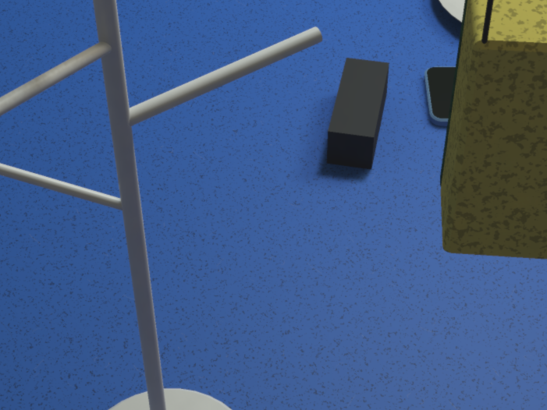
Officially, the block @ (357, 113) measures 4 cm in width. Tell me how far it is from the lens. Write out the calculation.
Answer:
Actual size ≈ 4.0 cm, as given
Edges: (334, 108), (381, 117)
Size in the image = sqrt((381 - 334)^2 + (117 - 108)^2) = 48 px
Focal length ≈ 1120 px
Distance = focal length * actual size / size in the image = 1120 * 4.0 / 48 = 93.3 cm
